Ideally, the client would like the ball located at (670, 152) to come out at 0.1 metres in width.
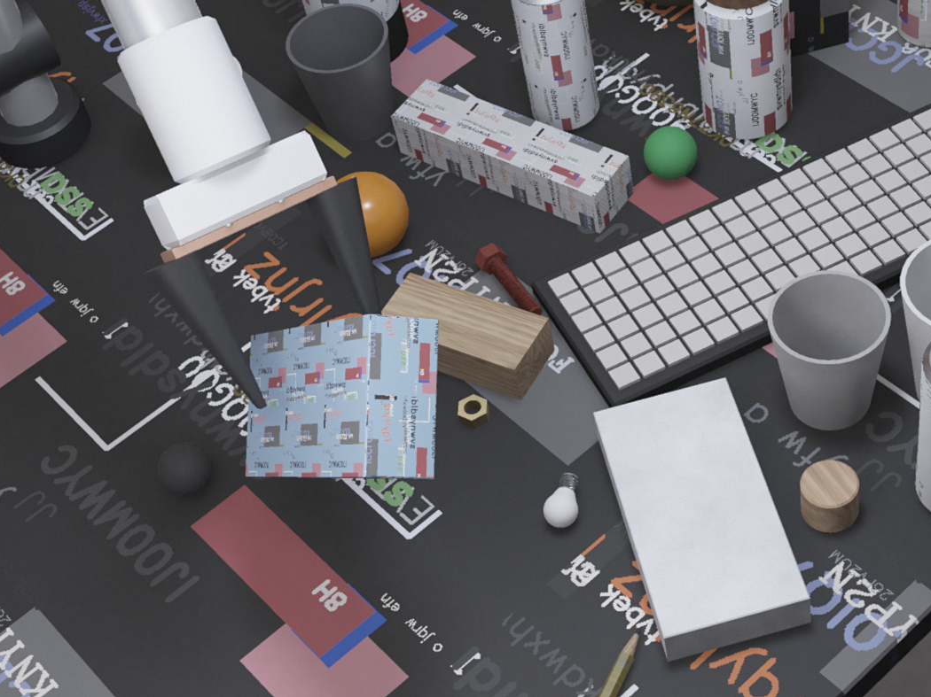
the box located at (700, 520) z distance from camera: 1.1 metres.
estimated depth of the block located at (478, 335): 1.21 metres.
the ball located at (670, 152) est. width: 0.04 metres.
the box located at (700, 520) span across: 0.09 metres.
